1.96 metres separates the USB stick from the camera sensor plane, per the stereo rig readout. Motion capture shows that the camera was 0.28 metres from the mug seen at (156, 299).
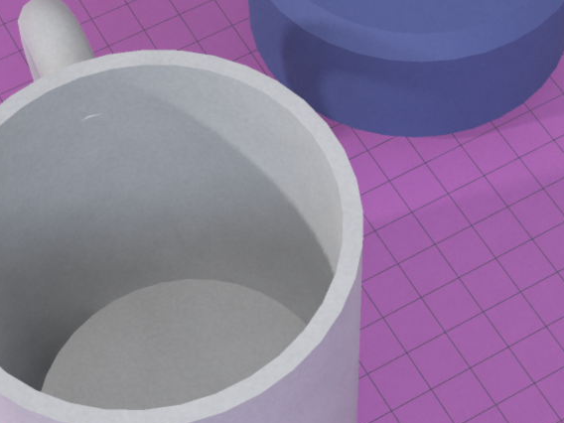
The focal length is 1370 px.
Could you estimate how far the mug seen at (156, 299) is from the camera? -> 0.28 metres
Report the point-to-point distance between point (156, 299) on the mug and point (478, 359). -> 0.067 metres
